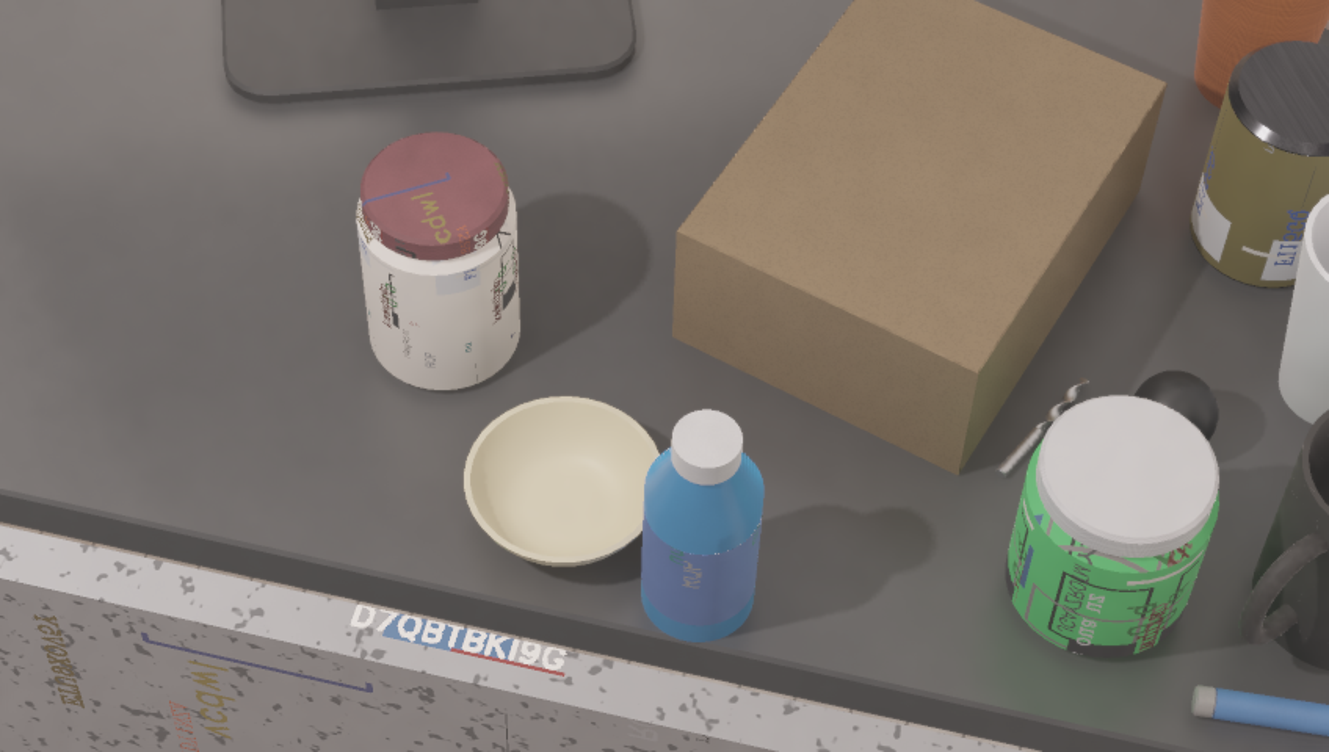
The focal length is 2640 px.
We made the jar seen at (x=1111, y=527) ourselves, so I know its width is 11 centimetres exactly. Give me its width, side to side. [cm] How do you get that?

Real span ≈ 11.0 cm, as given
There's nothing to calculate: the width is 11.0 cm.
